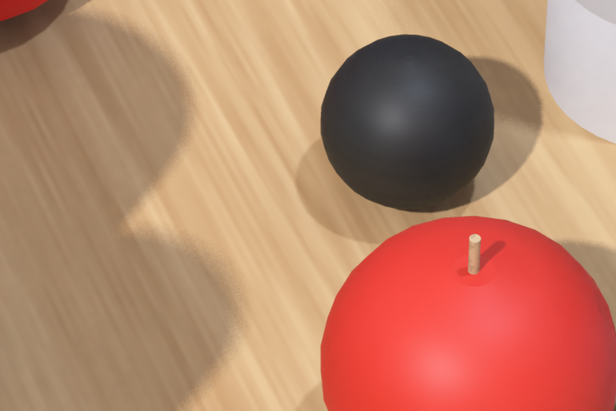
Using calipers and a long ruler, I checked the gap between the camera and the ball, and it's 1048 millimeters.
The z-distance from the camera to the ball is 1048 millimeters.
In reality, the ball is 57 millimeters wide.
